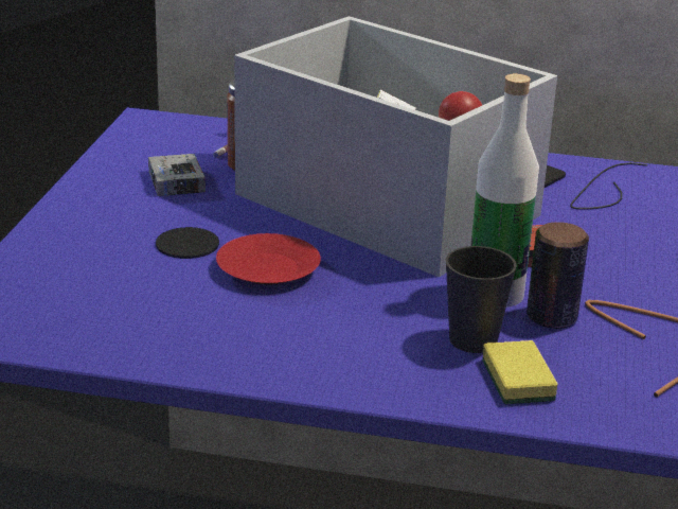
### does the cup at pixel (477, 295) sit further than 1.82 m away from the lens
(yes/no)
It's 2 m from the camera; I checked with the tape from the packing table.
yes

